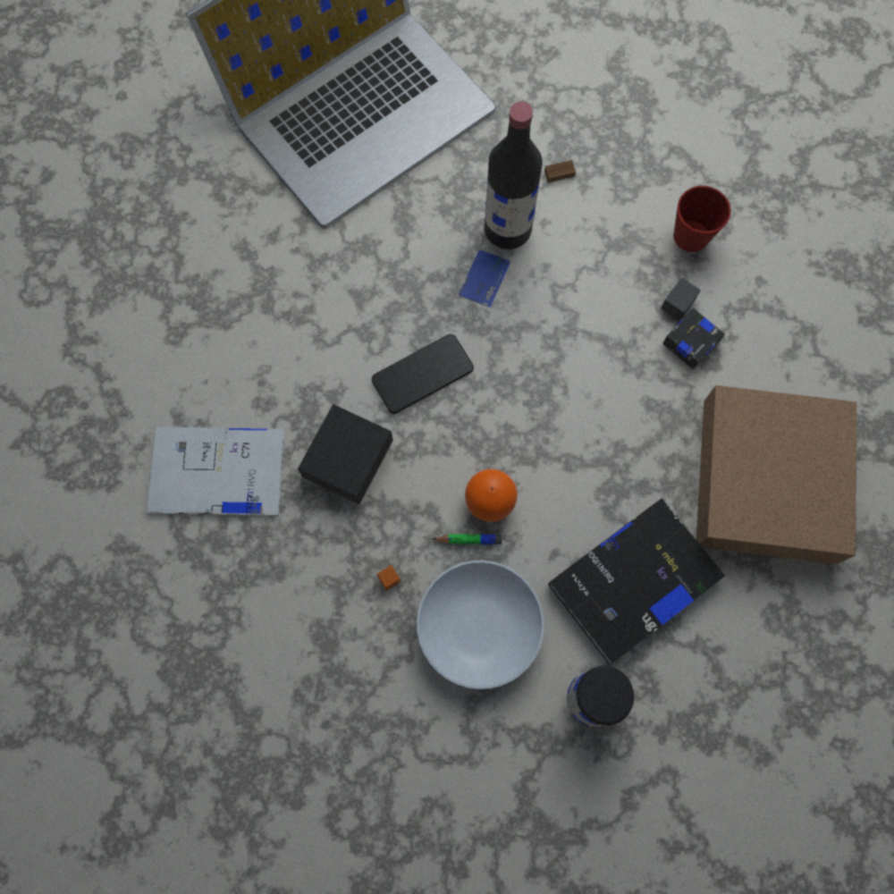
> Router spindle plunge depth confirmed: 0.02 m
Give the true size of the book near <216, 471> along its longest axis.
close to 0.19 m
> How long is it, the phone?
Roughly 0.15 m at its longest.
